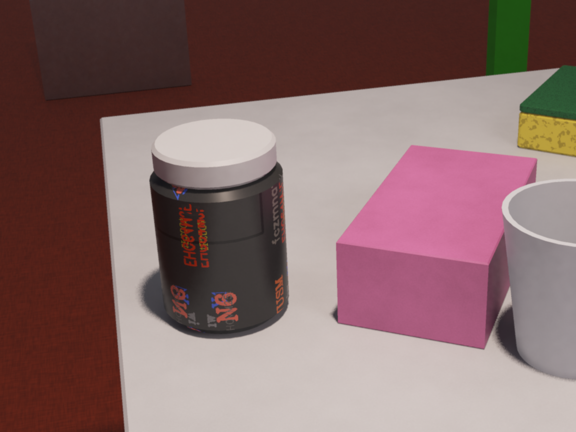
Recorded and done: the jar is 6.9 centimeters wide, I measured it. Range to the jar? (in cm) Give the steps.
Physical span = 6.9 cm (your figure)
Endpoints: (155, 230), (285, 222)
Span in pixels = sqrt((285 - 155)^2 + (230 - 222)^2) = 130 px
Focal length ≈ 980 px
Depth = focal length * physical span / span in pixels = 980 * 6.9 / 130 = 52.0 cm
